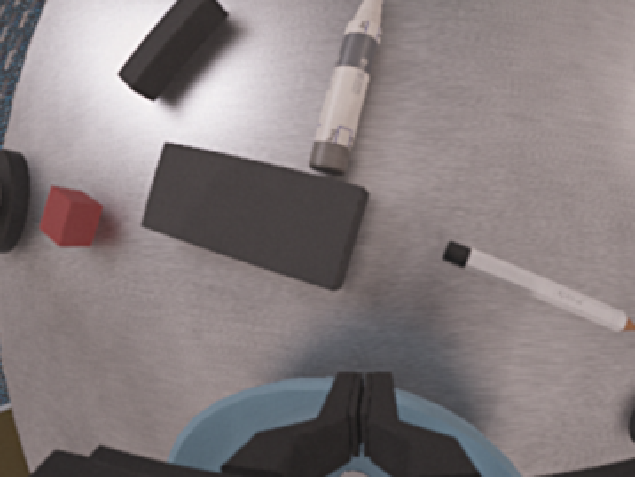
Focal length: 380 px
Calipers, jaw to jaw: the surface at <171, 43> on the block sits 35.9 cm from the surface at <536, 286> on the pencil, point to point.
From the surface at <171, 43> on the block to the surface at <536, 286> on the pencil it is 35.9 cm.
